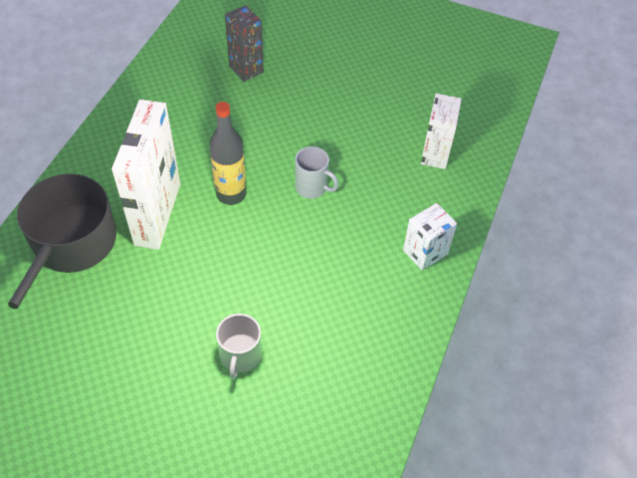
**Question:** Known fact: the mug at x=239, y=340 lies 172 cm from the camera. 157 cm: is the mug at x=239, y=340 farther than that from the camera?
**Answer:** yes

